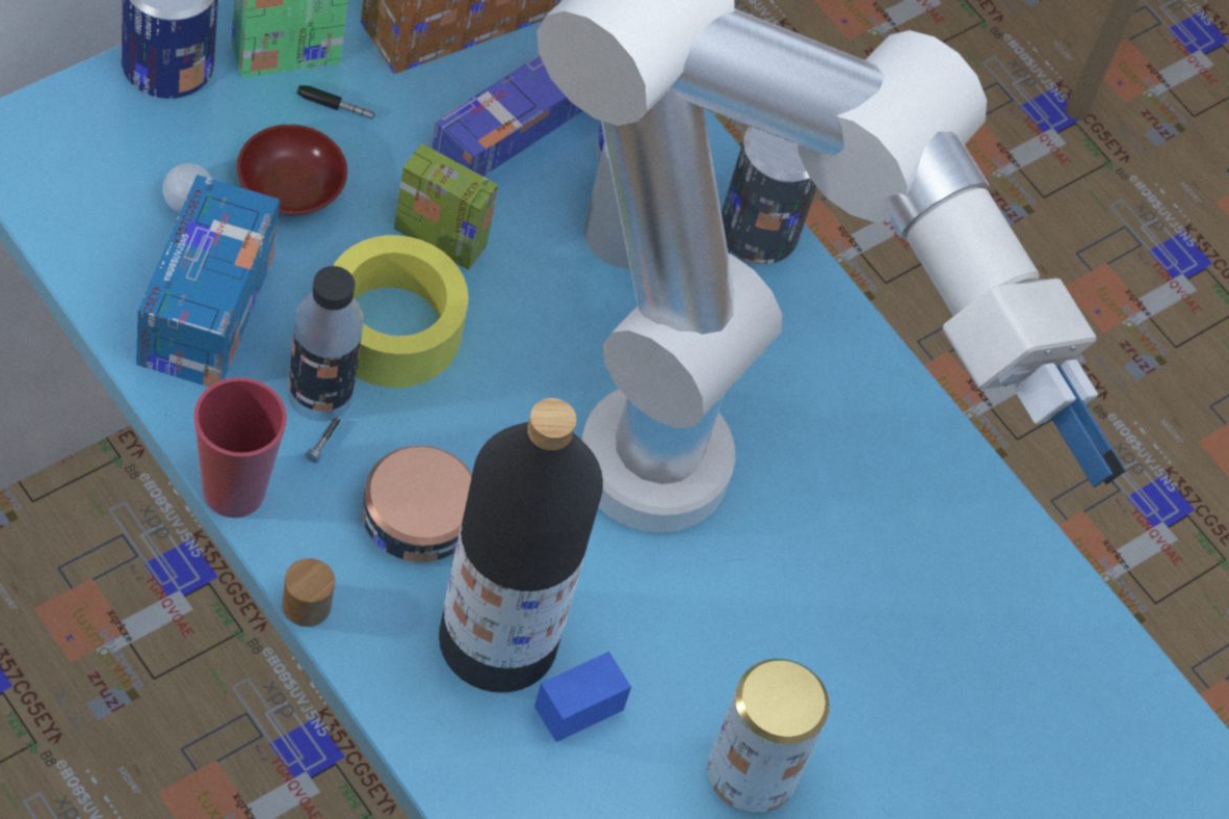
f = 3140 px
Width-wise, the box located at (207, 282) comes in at 0.08 m.
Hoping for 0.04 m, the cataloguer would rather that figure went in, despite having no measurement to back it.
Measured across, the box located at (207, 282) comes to 0.08 m.
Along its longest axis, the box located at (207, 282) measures 0.15 m.
